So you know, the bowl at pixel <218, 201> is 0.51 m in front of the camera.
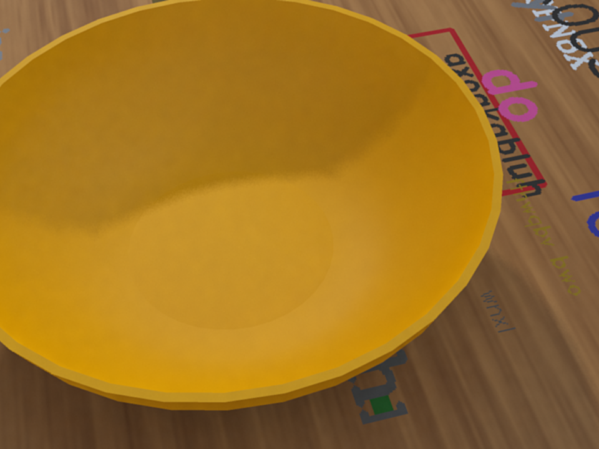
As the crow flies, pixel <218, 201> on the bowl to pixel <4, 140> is 0.12 m.
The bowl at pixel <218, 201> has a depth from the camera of 0.51 m.
